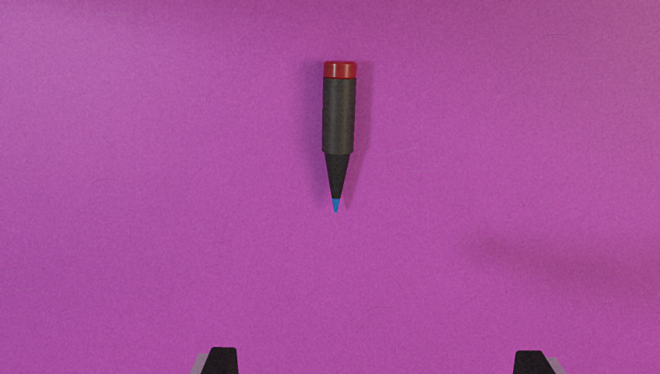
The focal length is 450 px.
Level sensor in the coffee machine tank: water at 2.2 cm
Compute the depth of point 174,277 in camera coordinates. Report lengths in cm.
29.9

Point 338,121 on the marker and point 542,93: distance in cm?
11.9

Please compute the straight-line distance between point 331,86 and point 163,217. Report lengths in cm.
13.7

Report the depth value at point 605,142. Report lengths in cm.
26.5

